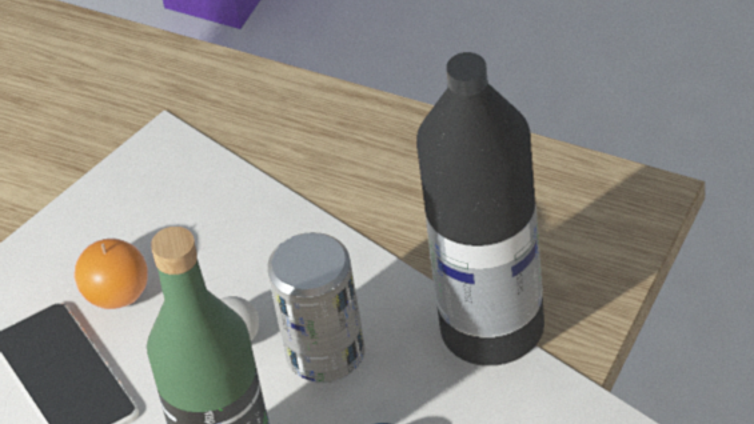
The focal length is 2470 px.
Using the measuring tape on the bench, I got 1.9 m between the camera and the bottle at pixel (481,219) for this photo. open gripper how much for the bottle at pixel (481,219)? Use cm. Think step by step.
Distance from the camera = 190.0 cm (from the question)
Opposite edges: (425, 213), (535, 204)
Size in pixels = √((535 - 425)² + (213 - 204)²) = 110 px
Actual size = distance from the camera × size in pixels / focal length = 190.0 × 110 / 2470 = 8.5 cm
